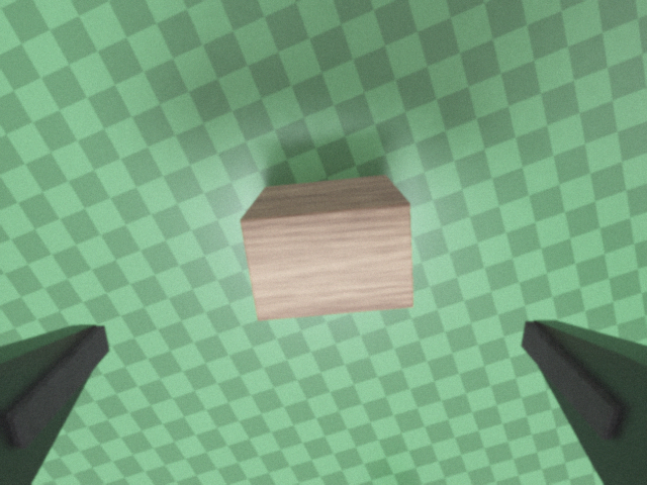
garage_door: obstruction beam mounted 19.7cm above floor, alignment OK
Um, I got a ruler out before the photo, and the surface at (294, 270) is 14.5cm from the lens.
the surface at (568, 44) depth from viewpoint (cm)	17.5
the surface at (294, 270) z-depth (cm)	14.5
